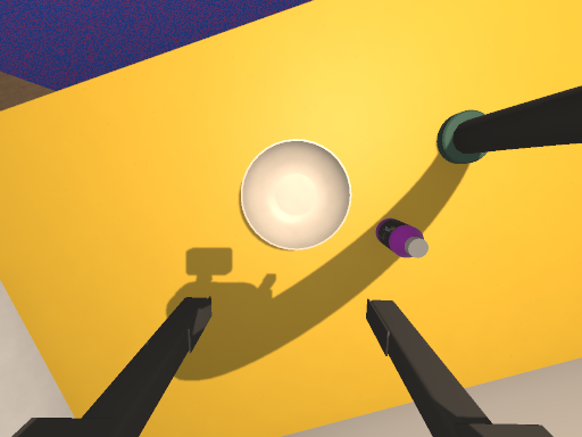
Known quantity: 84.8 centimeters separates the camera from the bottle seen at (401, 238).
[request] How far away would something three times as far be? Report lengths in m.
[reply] That would be 2.544 m.
